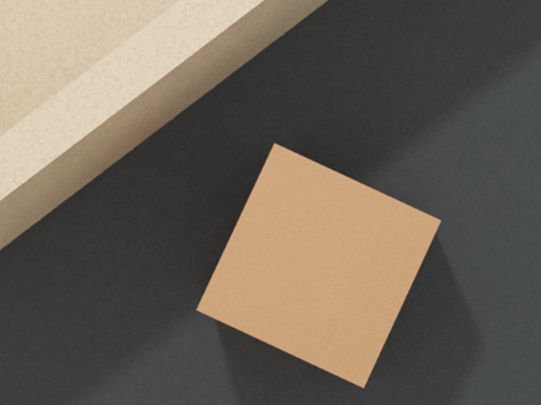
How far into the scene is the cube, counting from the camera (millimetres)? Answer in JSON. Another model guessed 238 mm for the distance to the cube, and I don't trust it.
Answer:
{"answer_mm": 468}
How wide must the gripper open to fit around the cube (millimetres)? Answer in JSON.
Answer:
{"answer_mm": 49}
